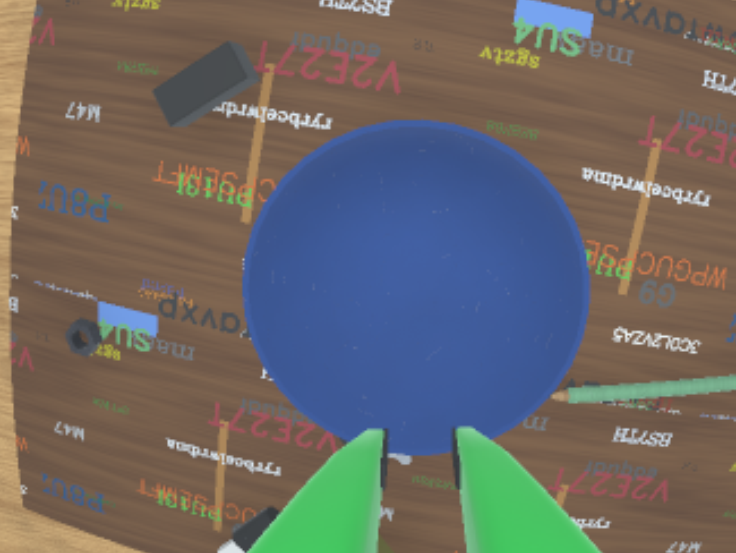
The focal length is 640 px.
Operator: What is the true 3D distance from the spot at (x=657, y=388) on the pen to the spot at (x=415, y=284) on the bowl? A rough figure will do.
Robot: 15cm.
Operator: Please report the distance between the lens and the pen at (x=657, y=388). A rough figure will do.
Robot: 32cm.
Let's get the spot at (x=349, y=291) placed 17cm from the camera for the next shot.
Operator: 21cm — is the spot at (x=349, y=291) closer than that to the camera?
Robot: No.
